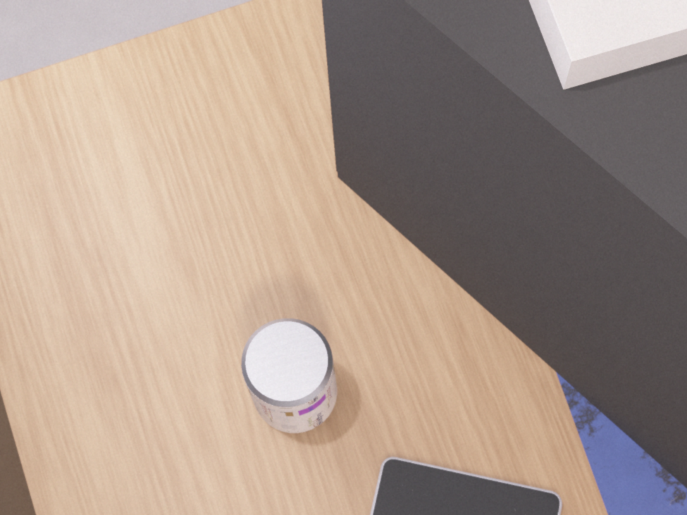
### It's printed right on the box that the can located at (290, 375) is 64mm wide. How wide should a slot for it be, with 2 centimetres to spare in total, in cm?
8.4 centimetres

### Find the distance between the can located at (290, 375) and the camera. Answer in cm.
roughly 96.3 centimetres

